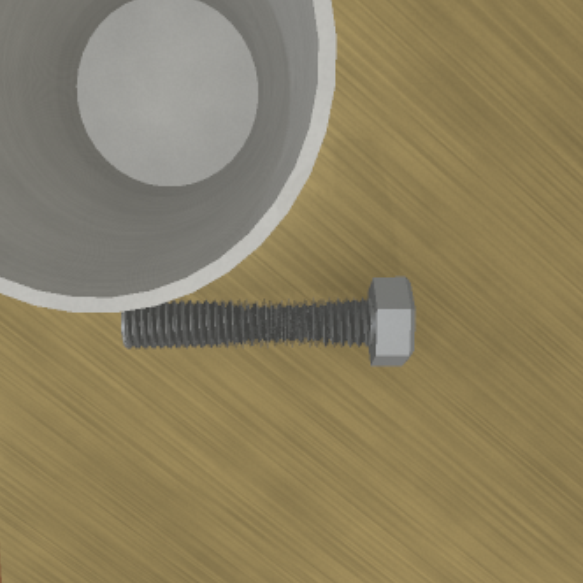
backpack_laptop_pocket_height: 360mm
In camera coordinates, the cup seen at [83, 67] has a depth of 234mm.
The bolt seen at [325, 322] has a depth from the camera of 237mm.
